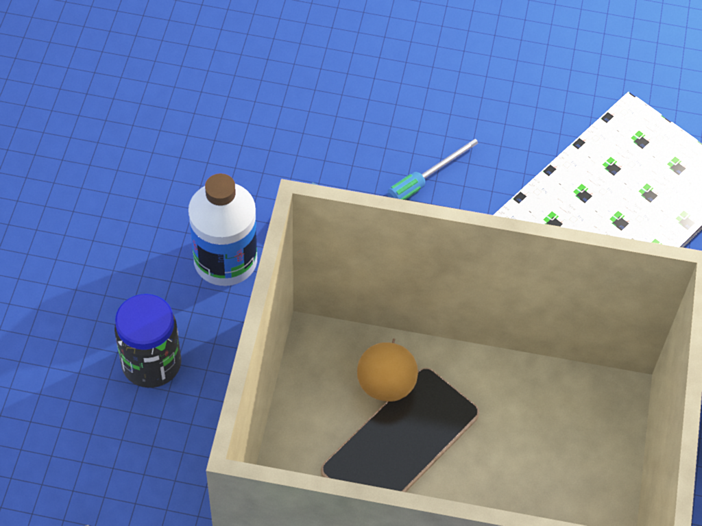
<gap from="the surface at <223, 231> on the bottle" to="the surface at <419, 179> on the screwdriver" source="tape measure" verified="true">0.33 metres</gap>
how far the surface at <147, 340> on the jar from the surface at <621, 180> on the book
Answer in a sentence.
In the real scene, the surface at <147, 340> on the jar and the surface at <621, 180> on the book are separated by 0.73 metres, point to point.
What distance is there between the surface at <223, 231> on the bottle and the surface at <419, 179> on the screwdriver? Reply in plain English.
Straight-line distance, the surface at <223, 231> on the bottle to the surface at <419, 179> on the screwdriver: 0.33 metres.
